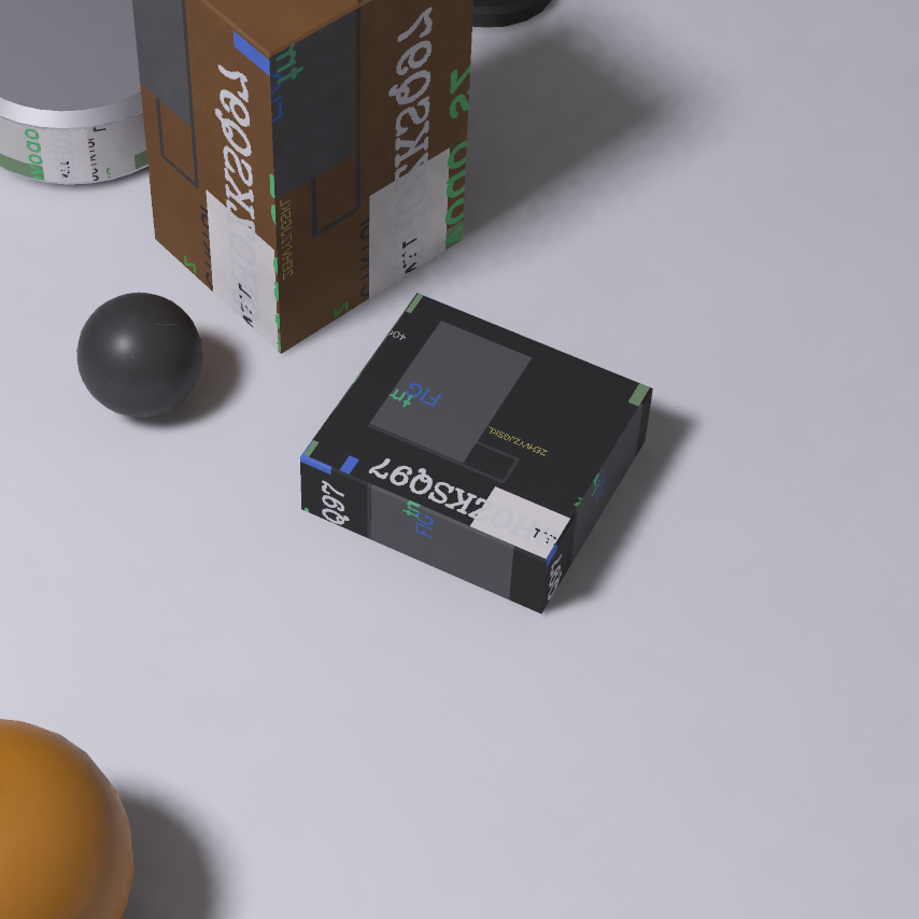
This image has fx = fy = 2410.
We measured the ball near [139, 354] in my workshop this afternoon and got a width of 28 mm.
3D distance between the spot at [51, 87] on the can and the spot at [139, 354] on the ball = 90 mm.
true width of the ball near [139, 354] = 28 mm.
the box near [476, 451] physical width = 64 mm.
